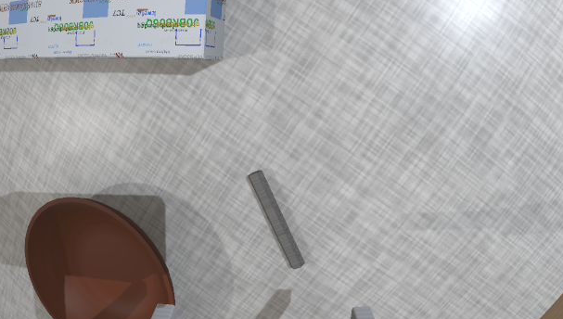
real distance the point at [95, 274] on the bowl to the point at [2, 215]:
11 cm
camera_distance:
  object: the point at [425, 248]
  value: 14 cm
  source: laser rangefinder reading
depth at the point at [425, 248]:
14 cm
